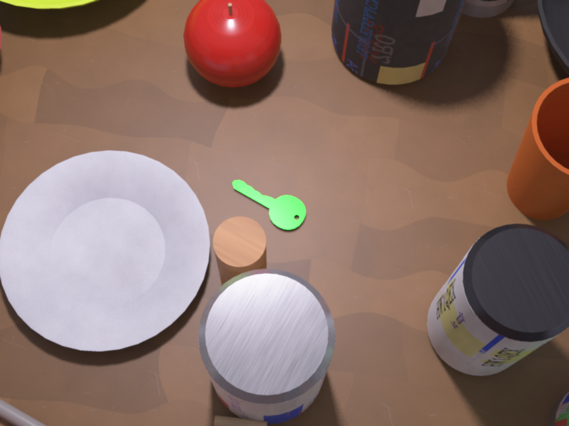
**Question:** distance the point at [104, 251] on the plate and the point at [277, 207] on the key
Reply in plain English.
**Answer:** Looks like 4.8 inches.

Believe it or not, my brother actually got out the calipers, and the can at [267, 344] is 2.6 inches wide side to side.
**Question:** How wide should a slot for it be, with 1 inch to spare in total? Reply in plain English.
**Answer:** It works out to 3.6 inches.

